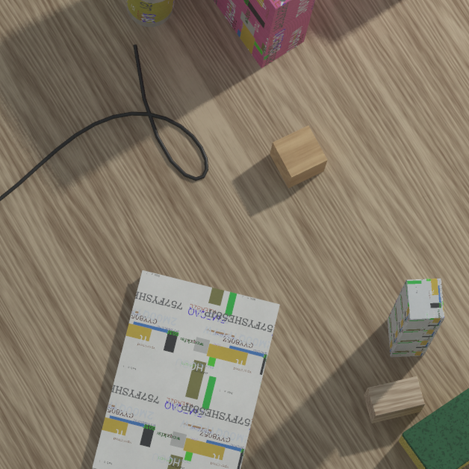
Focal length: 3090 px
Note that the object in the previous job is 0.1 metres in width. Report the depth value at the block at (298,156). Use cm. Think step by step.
Real size ≈ 5.4 cm
Endpoints: (277, 167), (320, 146)
Size in pixels = √((320 - 277)² + (167 - 146)²) = 48 px
Depth = focal length × real size / size in pixels = 3090 × 5.4 / 48 = 347.6 cm
